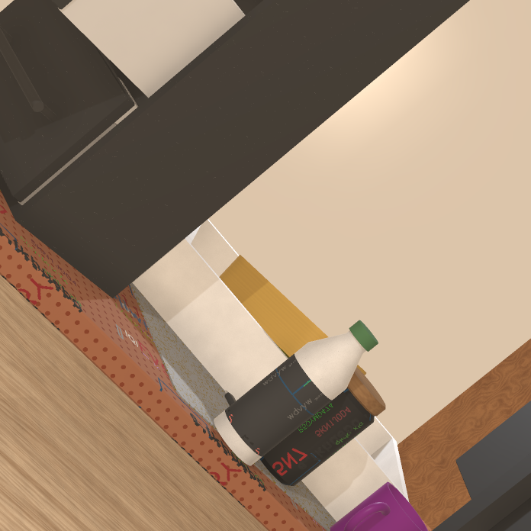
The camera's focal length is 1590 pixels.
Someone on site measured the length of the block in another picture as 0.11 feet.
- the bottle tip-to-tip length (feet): 0.6
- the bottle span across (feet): 0.2
